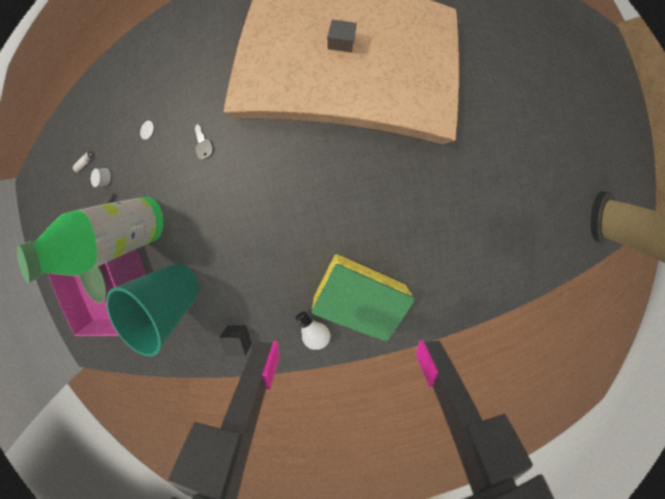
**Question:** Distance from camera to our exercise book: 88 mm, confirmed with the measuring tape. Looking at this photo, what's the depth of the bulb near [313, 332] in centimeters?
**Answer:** 24.4cm

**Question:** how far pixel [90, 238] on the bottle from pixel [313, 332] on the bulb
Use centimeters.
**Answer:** 23.7cm

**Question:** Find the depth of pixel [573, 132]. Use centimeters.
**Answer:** 19.3cm

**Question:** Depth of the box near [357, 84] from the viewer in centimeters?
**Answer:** 17.3cm

